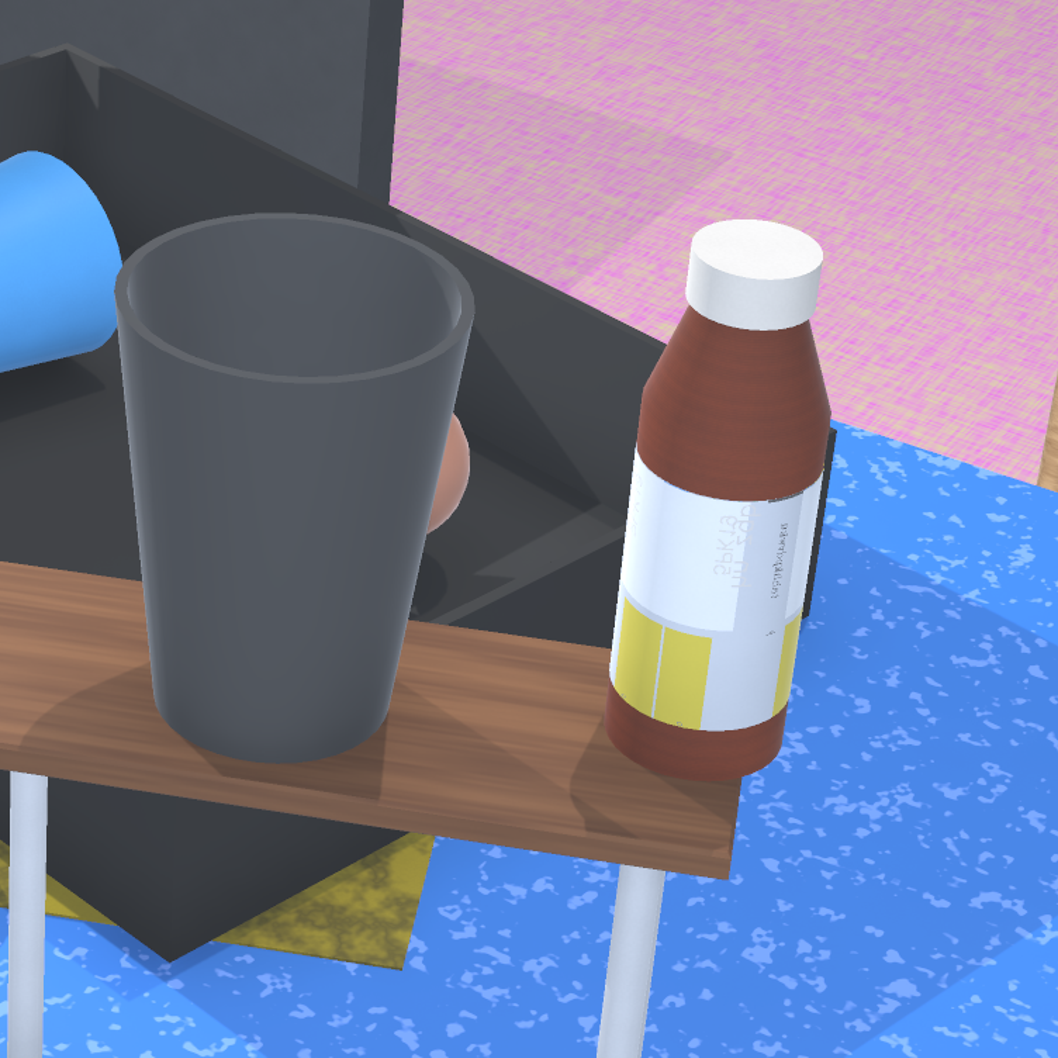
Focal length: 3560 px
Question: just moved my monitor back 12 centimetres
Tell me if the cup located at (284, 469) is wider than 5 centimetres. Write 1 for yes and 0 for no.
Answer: 1

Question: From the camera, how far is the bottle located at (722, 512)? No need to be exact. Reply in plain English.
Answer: The bottle located at (722, 512) sits 82 centimetres from the camera.

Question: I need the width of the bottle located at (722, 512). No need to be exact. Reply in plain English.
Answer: For the bottle located at (722, 512), the width is 4 centimetres.

